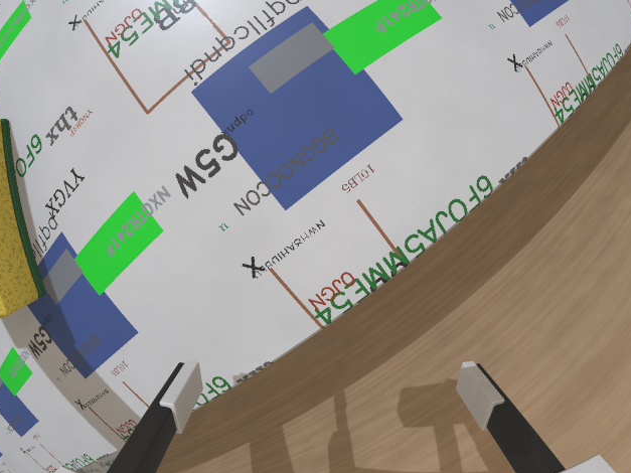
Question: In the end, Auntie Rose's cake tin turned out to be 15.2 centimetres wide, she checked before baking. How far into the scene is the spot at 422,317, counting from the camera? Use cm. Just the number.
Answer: 35

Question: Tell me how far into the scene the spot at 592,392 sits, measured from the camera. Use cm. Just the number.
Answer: 13.4

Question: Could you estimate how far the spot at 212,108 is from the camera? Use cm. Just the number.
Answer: 12.4

